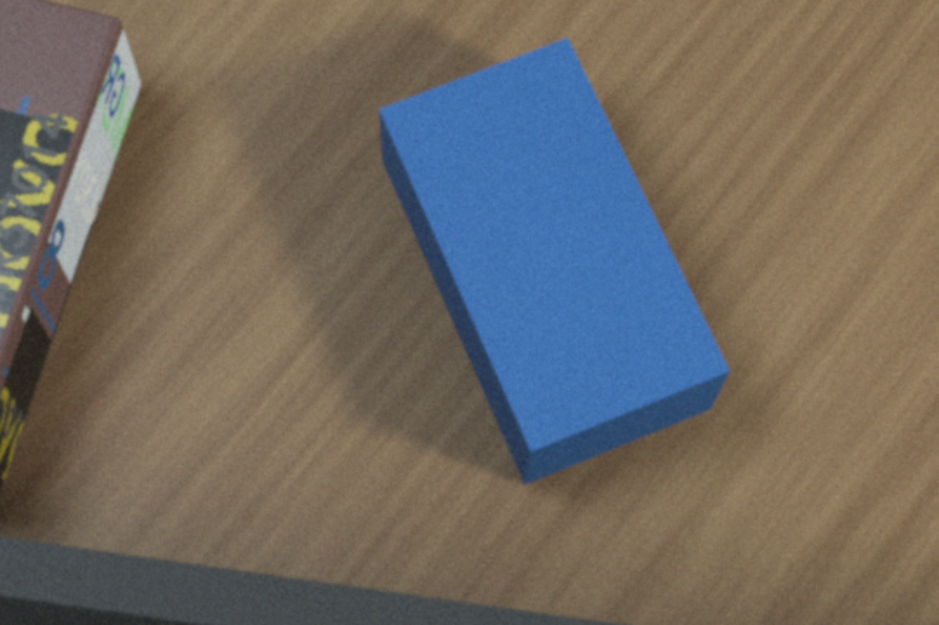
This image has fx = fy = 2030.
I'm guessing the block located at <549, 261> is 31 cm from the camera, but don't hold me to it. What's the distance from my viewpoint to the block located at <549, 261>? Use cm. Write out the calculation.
Real size ≈ 4.1 cm
Edge pixels: (444, 303), (651, 212)
Apparent size = sqrt((651 - 444)^2 + (303 - 212)^2) = 226 px
Depth = focal length * real size / apparent size = 2030 * 4.1 / 226 = 36.8 cm
